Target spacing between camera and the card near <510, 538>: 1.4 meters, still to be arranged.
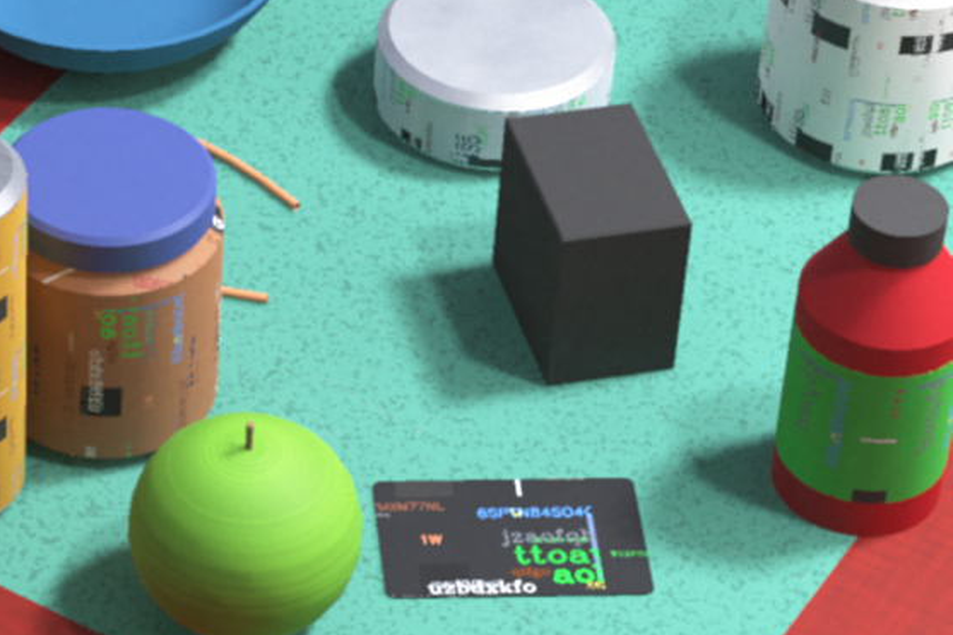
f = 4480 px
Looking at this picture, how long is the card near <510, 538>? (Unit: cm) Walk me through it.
Depth ≈ 144.9 cm
Edges: (379, 540), (644, 536)
Apparent span = sqrt((644 - 379)^2 + (540 - 536)^2) = 265 px
Physical span = depth * apparent span / focal length = 144.9 * 265 / 4480 = 8.6 cm
